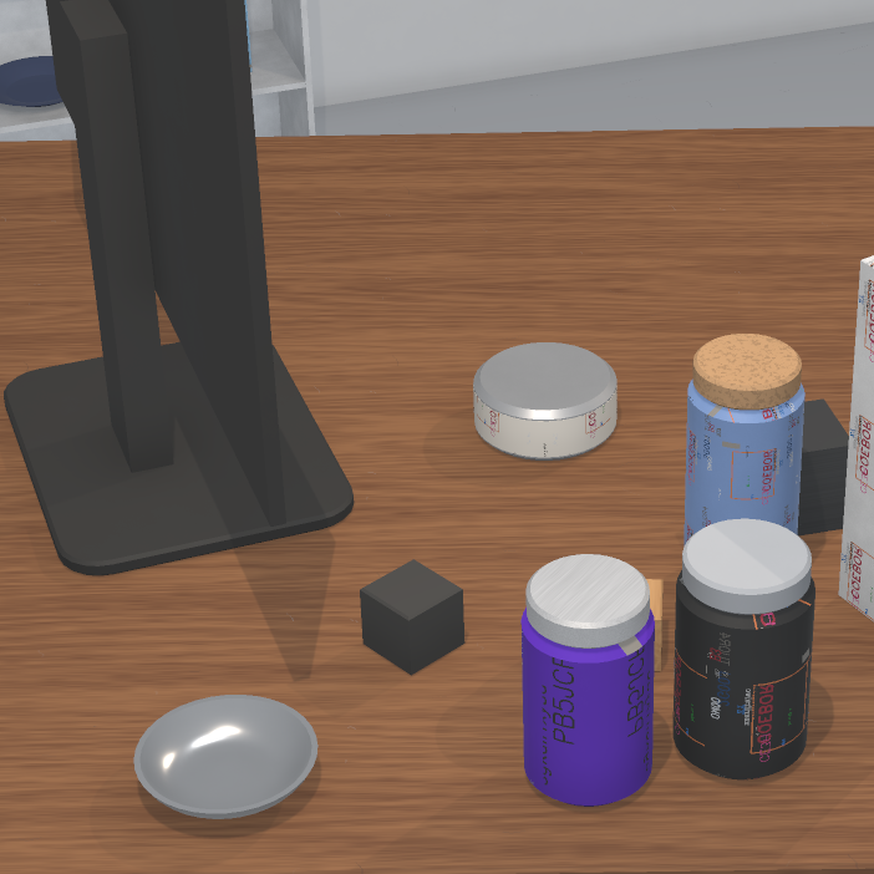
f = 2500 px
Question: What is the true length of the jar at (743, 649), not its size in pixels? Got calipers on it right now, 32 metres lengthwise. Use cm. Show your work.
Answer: 32 metres can't be right, so I'll go by the picture.
Distance from the camera ≈ 120.3 cm
Endpoints: (739, 779), (748, 520)
Size in pixels = √((748 - 739)² + (779 - 520)²) = 259 px
Physical size = distance from the camera × size in pixels / focal length = 120.3 × 259 / 2500 = 12.5 cm
